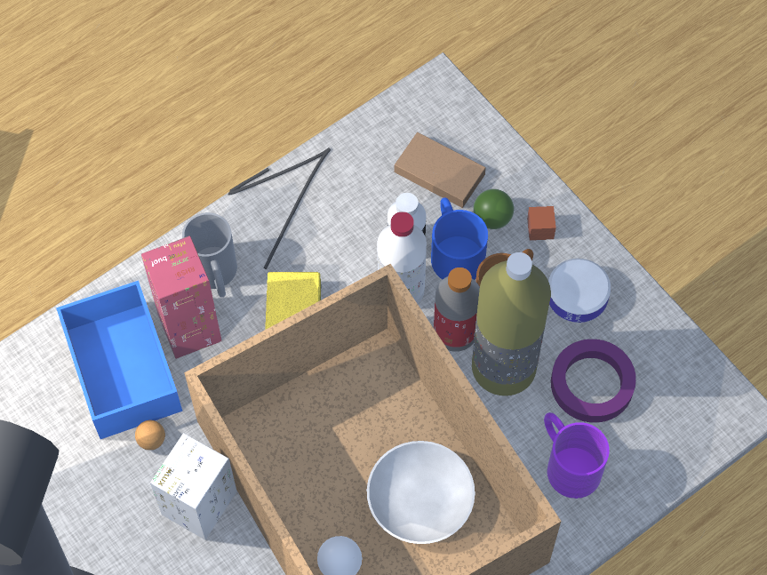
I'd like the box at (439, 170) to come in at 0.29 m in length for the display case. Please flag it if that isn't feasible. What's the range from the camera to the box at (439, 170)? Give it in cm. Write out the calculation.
Physical span ≈ 11.4 cm
Edge pixels: (404, 151), (474, 188)
Span in pixels = √((474 - 404)² + (188 - 151)²) = 79 px
Focal length ≈ 1740 px
Distance = focal length × physical span / span in pixels = 1740 × 11.4 / 79 = 251.1 cm
